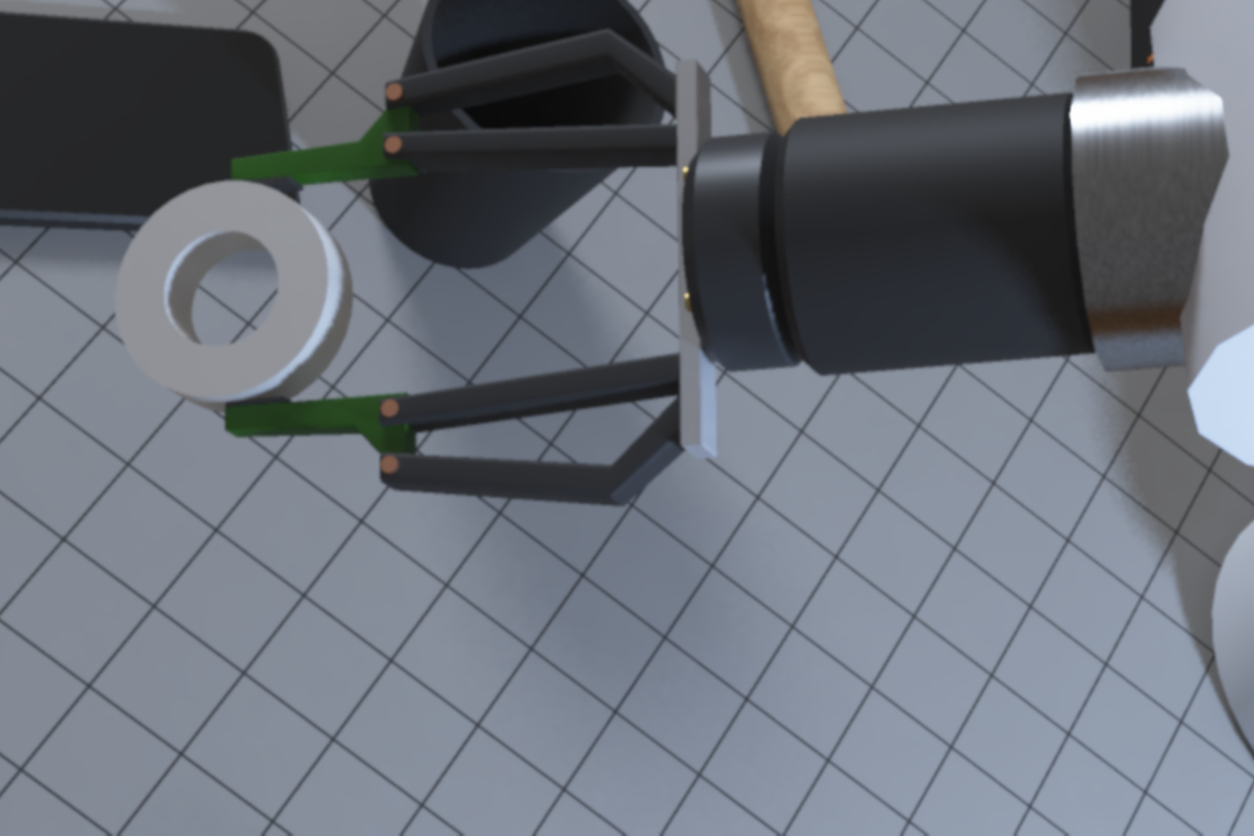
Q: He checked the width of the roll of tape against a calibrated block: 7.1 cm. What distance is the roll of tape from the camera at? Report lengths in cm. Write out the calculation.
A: Actual span ≈ 7.1 cm (given)
Edges: (137, 233), (329, 361)
Span in pixels = √((329 − 137)² + (361 − 233)²) = 231 px
Focal length ≈ 3370 px
Depth = focal length × actual span ÷ span in pixels = 3370 × 7.1 ÷ 231 = 103.6 cm
